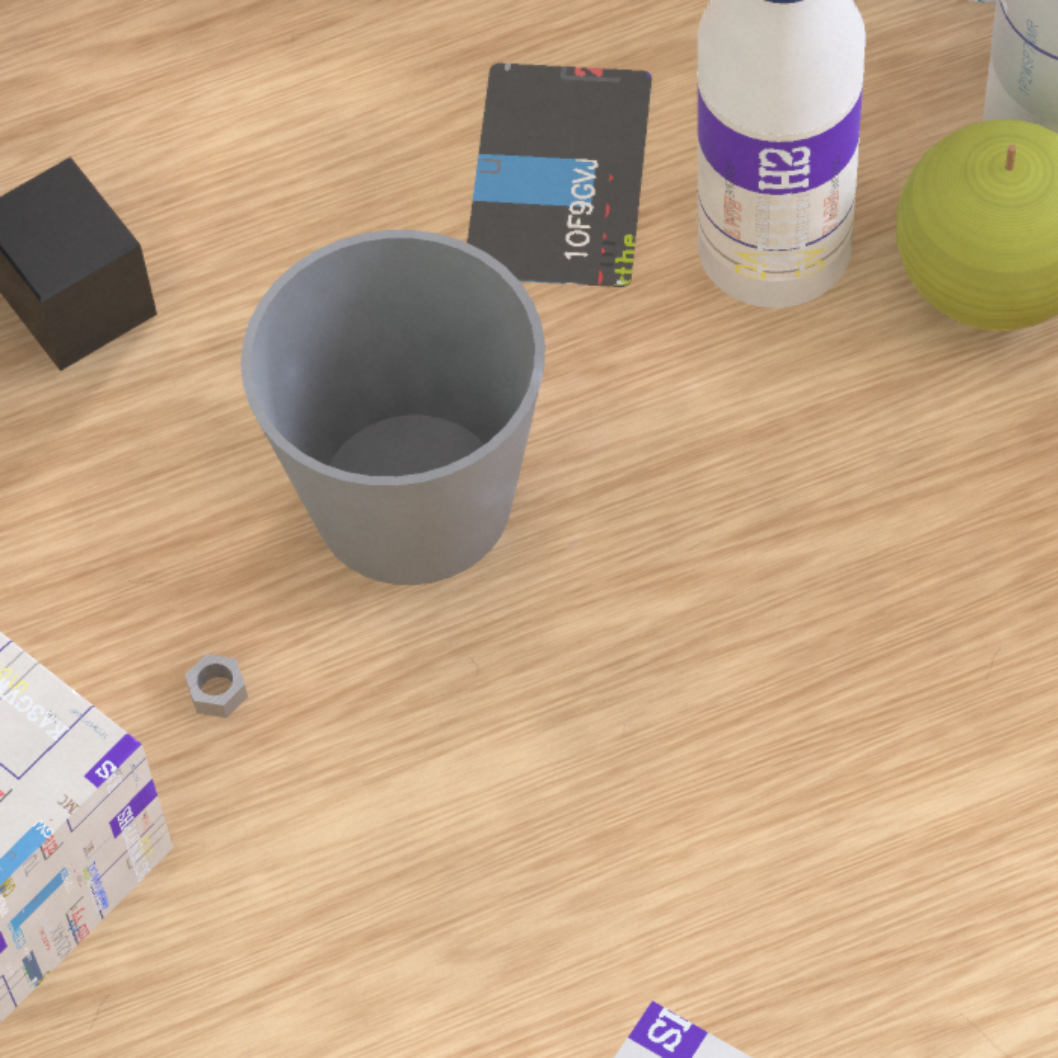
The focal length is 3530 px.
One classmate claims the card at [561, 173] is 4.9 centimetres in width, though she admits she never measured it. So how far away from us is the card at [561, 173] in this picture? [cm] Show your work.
Real size: about 5.3 cm
Endpoints: (478, 165), (640, 181)
Apparent size = sqrt((640 - 478)^2 + (181 - 165)^2) = 163 px
Depth = focal length * real size / apparent size = 3530 * 5.3 / 163 = 114.8 cm
